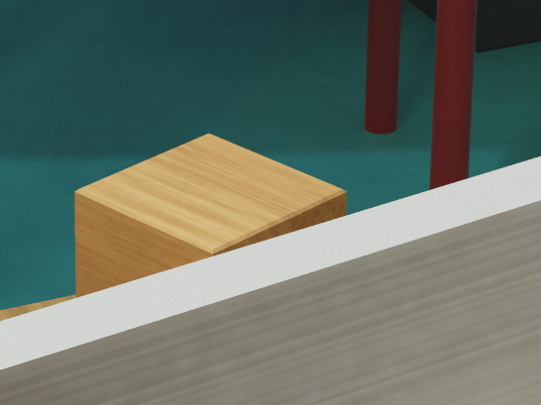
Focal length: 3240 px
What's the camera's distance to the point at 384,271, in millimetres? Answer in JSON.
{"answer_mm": 538}
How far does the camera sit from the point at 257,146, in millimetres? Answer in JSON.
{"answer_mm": 2698}
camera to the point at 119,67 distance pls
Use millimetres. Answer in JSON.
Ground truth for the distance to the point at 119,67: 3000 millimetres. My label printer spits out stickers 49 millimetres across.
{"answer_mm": 3000}
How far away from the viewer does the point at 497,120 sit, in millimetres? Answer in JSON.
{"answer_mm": 2909}
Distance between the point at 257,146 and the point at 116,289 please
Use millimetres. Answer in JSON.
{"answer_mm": 2302}
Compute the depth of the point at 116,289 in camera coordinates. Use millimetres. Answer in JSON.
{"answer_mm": 552}
